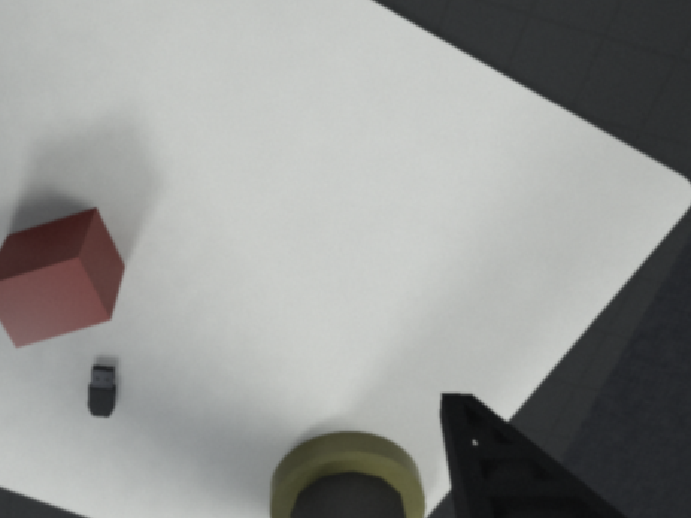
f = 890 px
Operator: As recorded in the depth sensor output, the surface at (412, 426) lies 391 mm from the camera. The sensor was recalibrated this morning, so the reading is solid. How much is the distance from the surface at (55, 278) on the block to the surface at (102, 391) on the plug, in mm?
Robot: approx. 81 mm
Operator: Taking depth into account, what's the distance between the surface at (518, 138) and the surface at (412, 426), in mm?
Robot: approx. 137 mm
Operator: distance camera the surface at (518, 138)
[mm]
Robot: approx. 327 mm
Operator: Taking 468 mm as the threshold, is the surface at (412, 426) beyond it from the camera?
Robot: no
